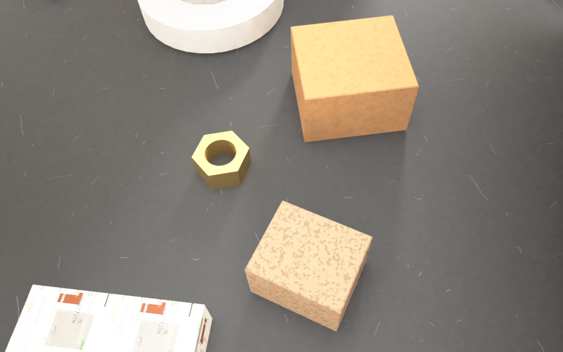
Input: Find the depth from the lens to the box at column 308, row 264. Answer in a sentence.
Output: Measured from the camera, the box at column 308, row 264 is 29.5cm away.
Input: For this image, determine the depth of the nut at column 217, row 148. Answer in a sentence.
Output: The distance between the lens and the nut at column 217, row 148 is 38.4cm.
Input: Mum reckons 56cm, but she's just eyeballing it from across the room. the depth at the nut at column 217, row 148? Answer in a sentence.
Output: The nut at column 217, row 148 has a depth from the camera of 38.4cm.
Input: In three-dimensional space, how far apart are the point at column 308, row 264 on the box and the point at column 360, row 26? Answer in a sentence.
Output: The Euclidean distance from the point at column 308, row 264 on the box to the point at column 360, row 26 measures 20.5cm.
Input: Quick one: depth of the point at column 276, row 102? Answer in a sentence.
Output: The point at column 276, row 102 is at a depth of 42cm.
